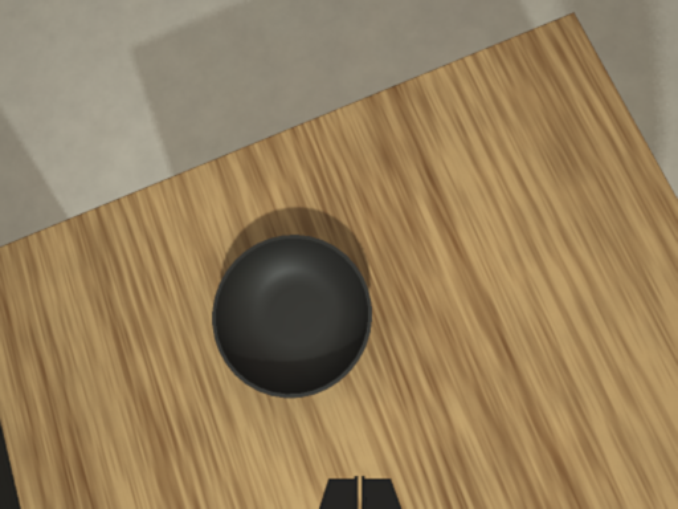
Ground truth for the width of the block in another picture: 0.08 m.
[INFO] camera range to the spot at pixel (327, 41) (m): 1.35
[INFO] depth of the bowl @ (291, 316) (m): 0.41
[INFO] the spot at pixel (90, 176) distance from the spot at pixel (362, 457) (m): 1.24
